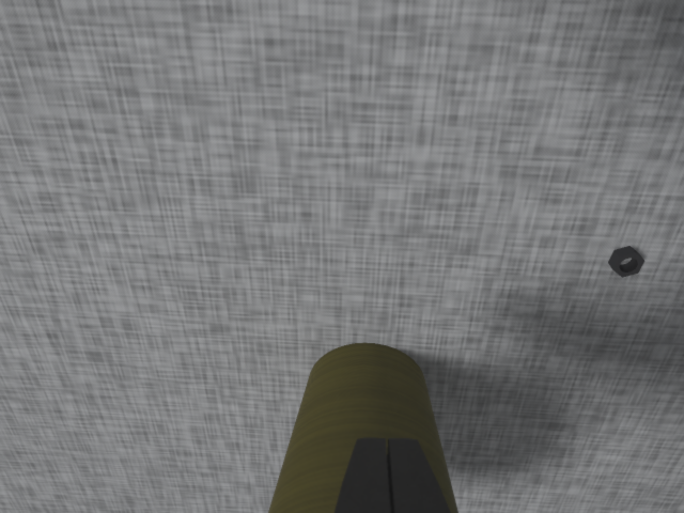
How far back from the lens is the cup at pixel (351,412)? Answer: roughly 19.1cm
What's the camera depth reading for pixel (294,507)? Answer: roughly 16.4cm
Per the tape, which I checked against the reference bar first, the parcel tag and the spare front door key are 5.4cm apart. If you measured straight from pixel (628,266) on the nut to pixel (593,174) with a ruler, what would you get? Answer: roughly 4.1cm
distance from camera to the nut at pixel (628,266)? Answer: roughly 19.5cm
